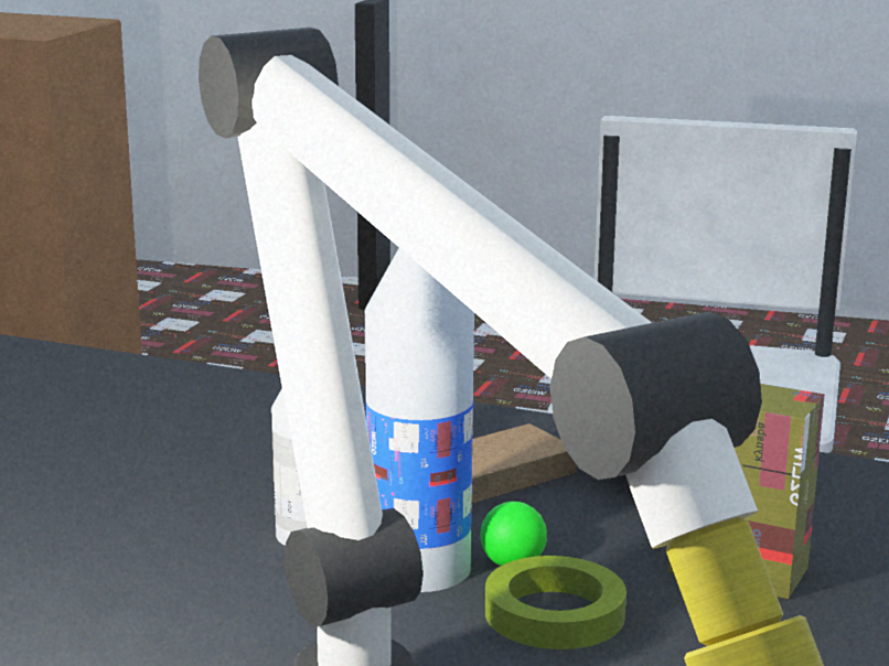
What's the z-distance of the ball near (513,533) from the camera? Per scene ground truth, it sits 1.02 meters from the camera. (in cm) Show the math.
Distance from the camera ≈ 102.0 cm (given)
There's nothing to calculate: the depth is 102.0 cm.
